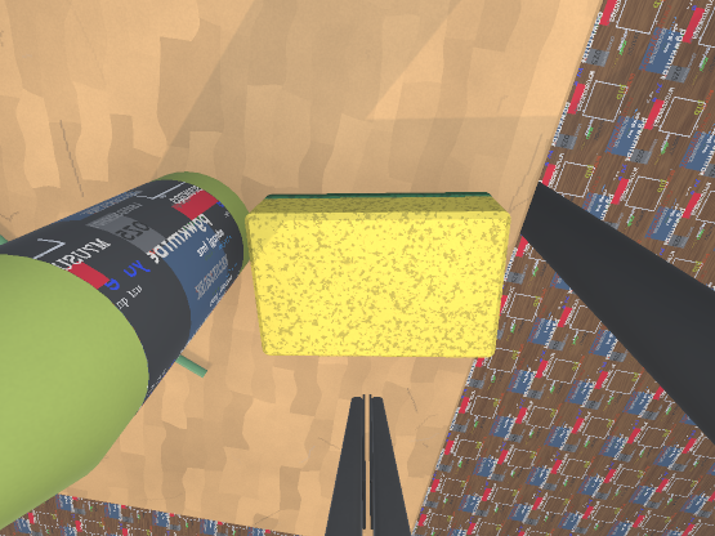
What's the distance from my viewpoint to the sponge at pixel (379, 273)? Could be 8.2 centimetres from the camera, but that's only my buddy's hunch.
The sponge at pixel (379, 273) sits about 14.2 centimetres away.
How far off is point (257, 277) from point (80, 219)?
5.6 centimetres or so.
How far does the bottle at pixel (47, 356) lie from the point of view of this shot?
It's about 7.2 centimetres away.
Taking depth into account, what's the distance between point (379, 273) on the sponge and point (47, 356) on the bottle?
I'd say 9.4 centimetres.
